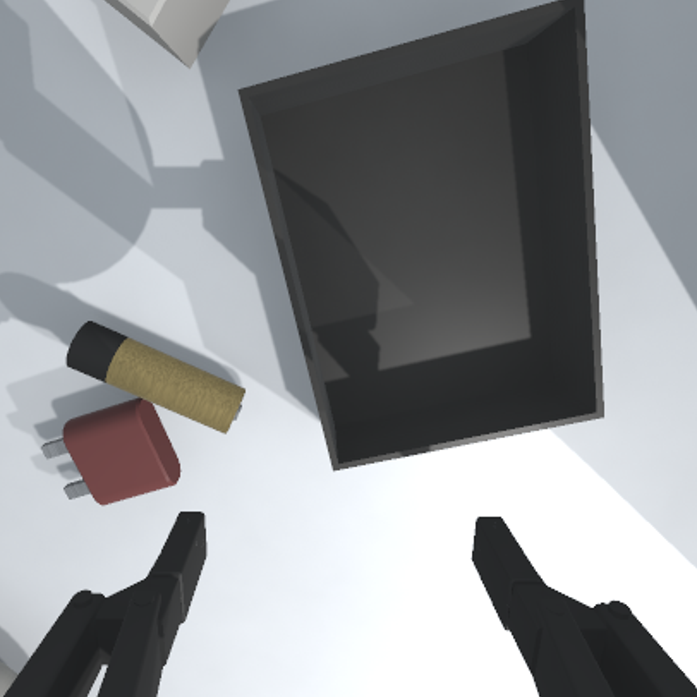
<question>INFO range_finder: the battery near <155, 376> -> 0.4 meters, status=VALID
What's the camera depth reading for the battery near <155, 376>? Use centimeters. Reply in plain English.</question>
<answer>The depth is 40 cm.</answer>
